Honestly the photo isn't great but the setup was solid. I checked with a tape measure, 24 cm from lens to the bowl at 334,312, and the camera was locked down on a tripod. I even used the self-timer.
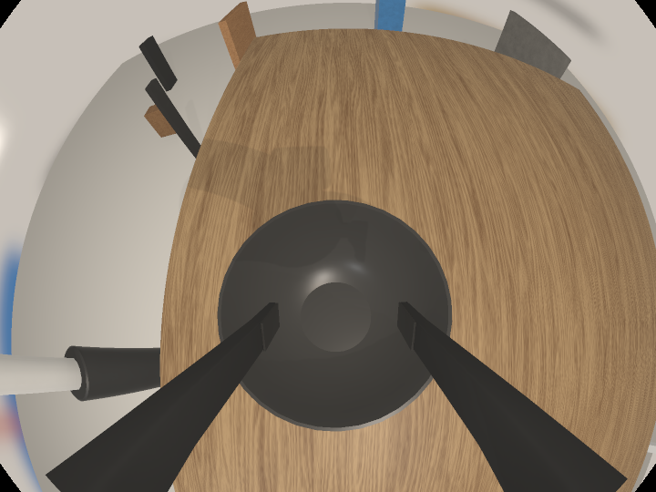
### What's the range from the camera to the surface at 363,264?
24.2 cm.

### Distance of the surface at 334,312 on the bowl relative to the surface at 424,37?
67.8 cm.

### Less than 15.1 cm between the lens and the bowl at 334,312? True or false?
False.

